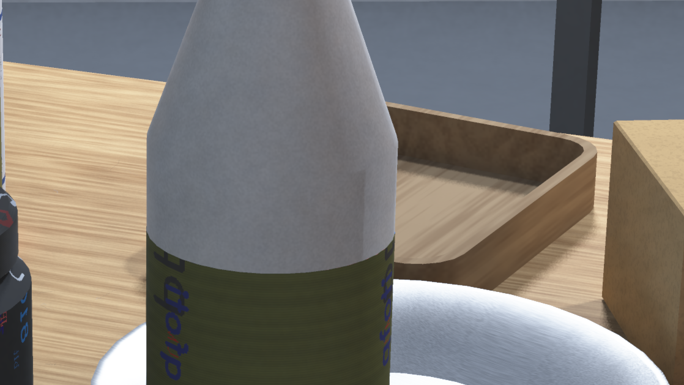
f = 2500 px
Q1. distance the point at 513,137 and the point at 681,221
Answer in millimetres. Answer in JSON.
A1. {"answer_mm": 212}

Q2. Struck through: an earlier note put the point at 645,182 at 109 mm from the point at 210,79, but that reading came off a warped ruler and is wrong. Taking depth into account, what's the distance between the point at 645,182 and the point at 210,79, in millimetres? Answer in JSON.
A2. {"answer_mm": 270}

